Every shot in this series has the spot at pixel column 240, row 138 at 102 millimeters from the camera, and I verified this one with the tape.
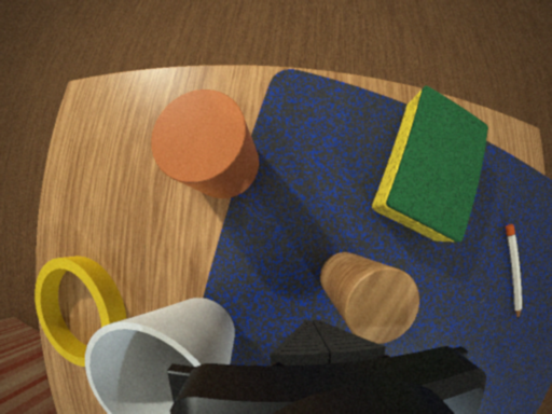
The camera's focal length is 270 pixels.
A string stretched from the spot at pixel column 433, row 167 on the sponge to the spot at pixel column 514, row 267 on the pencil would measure 111 millimeters.
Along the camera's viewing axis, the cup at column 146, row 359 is 111 millimeters out.
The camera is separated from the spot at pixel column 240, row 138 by 102 millimeters.
